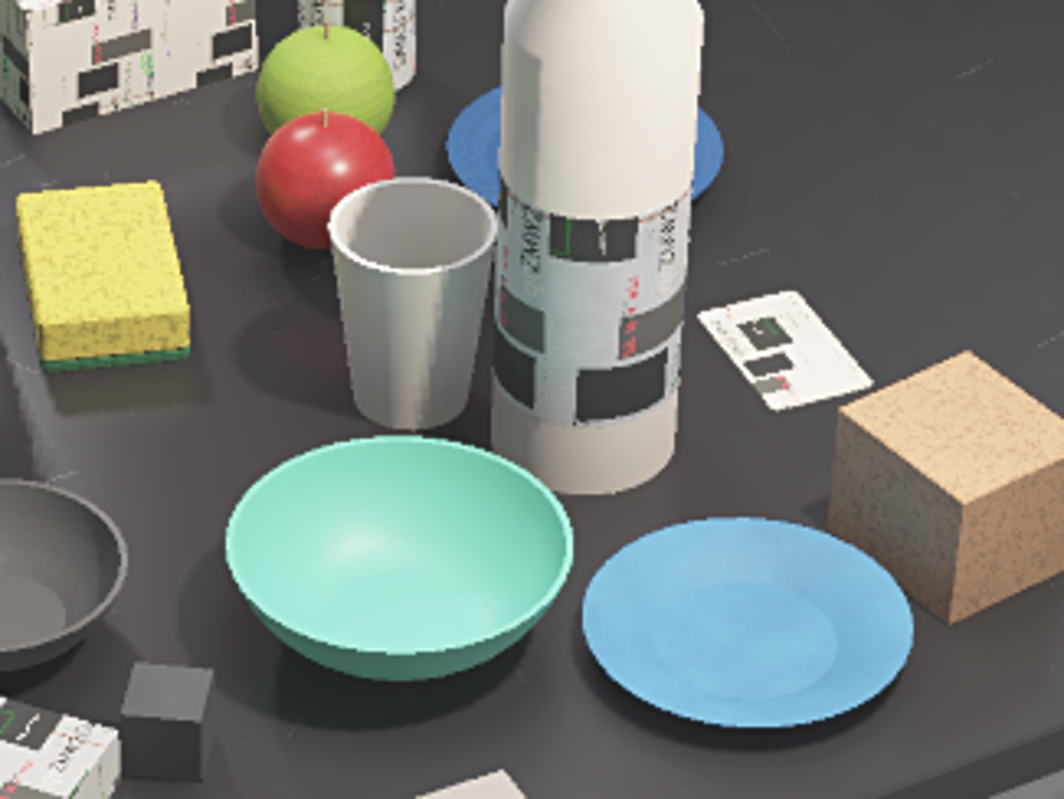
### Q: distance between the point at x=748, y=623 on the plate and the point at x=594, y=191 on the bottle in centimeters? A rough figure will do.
21 cm.

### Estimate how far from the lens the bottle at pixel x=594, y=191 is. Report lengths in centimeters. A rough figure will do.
191 cm.

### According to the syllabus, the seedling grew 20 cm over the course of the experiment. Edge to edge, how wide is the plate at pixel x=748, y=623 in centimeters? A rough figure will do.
15 cm.

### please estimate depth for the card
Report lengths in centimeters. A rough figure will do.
211 cm.

